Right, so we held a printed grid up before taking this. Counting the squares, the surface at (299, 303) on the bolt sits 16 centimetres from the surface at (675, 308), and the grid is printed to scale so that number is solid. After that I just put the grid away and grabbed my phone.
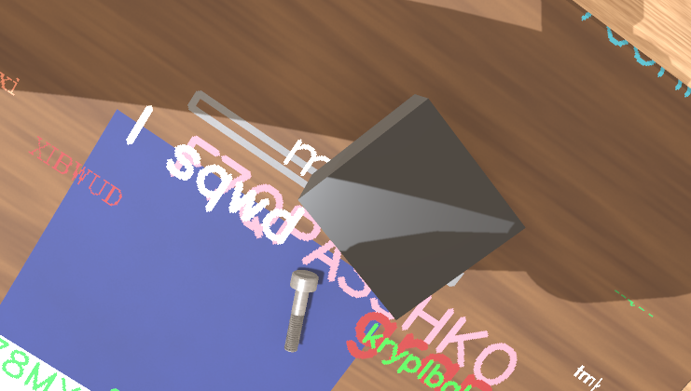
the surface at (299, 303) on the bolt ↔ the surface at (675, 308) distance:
16 centimetres
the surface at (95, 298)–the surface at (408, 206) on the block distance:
15.2 centimetres
